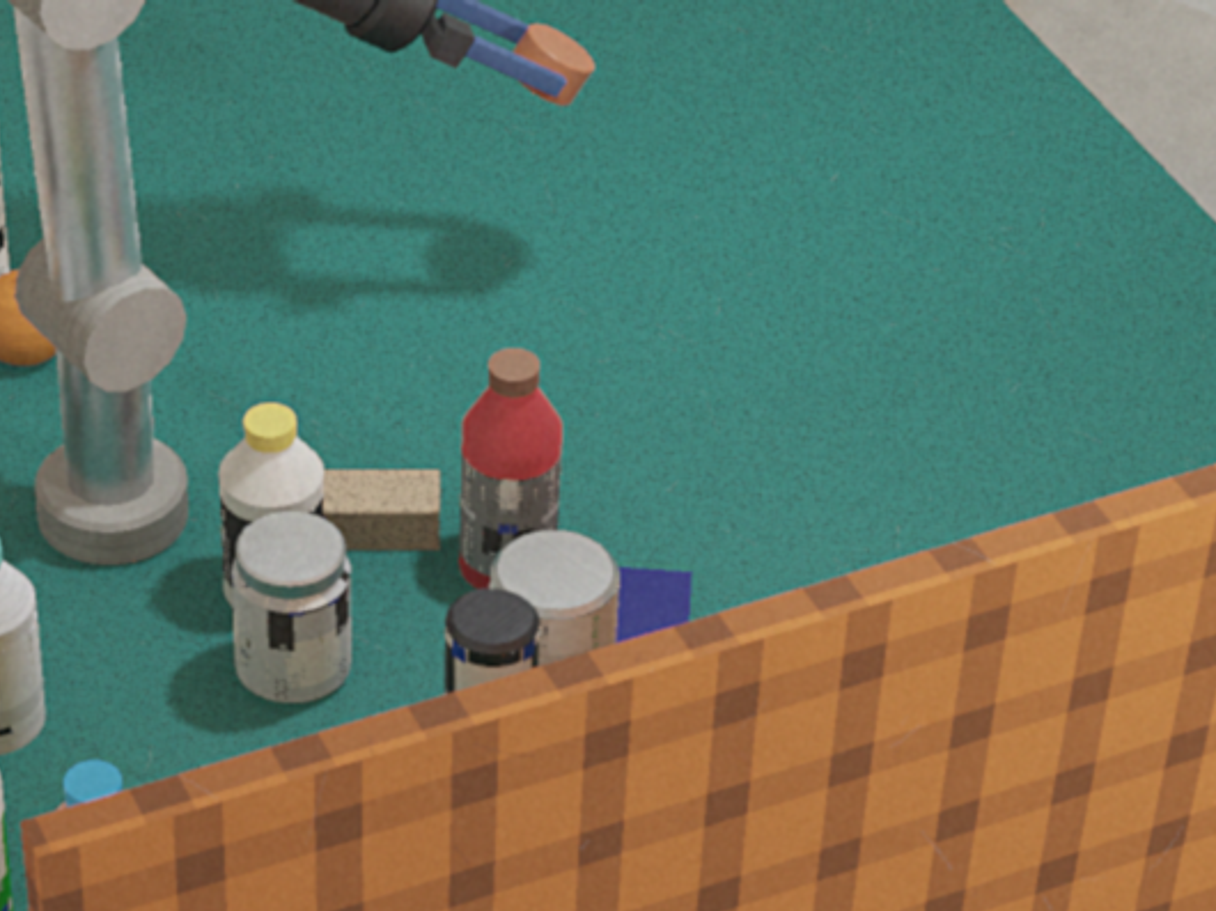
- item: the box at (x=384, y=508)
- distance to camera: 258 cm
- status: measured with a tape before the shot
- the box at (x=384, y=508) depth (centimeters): 258
